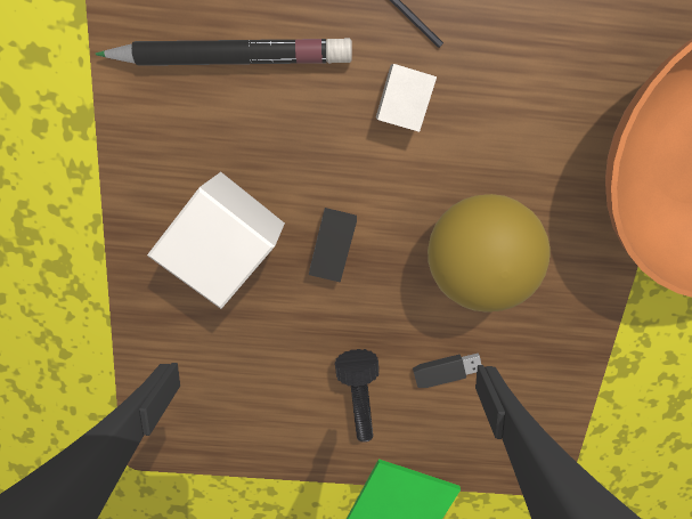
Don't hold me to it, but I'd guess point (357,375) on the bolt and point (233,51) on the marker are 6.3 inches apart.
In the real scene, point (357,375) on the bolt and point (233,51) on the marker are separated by 8 inches, point to point.
